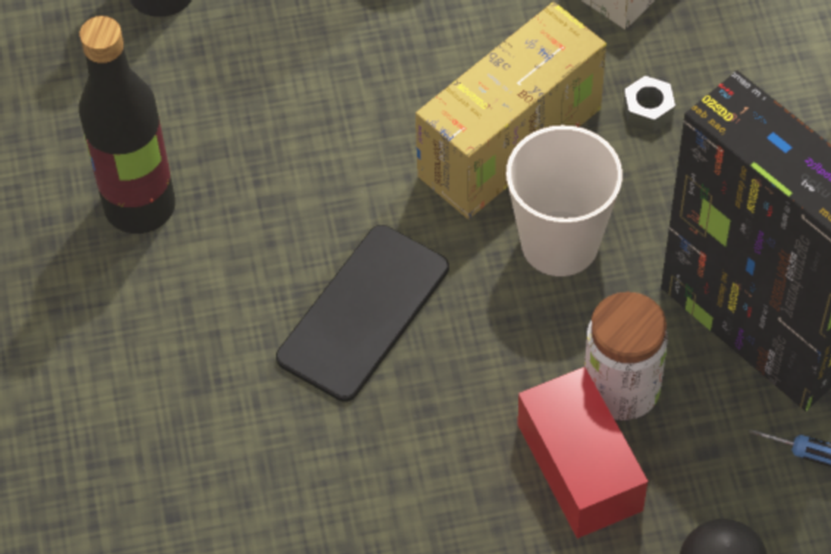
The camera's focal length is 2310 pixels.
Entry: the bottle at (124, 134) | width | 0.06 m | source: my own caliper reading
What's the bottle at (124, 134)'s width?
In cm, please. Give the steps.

Actual span ≈ 6.0 cm (as stated)
Answer: 6.0 cm
